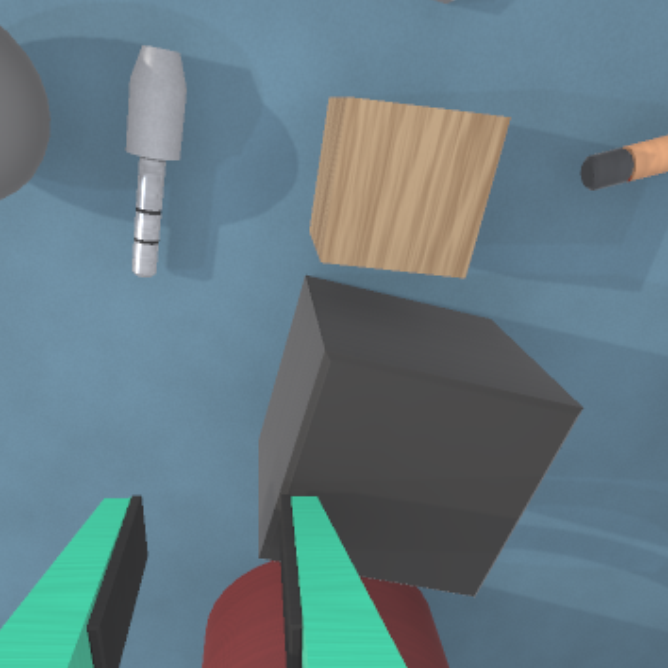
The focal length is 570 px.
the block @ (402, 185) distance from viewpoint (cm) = 12.3
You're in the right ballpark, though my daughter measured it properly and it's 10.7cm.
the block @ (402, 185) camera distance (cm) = 10.7
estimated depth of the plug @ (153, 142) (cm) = 11.4
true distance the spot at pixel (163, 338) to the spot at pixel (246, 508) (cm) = 5.9
